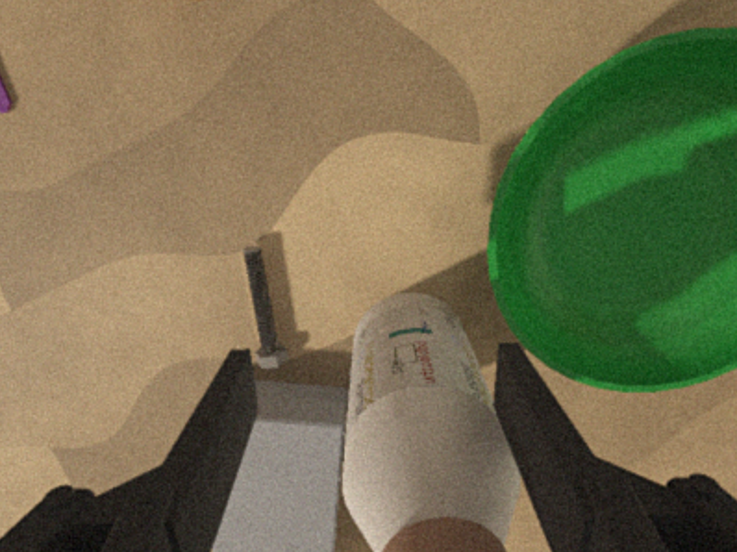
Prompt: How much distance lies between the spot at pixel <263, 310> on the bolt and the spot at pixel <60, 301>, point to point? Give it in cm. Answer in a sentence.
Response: The 3D distance between the spot at pixel <263, 310> on the bolt and the spot at pixel <60, 301> comes to 9.2 cm.

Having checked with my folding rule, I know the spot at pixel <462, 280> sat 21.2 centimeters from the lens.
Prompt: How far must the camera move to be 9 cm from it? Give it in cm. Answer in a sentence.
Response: That comes to 12.2 cm.

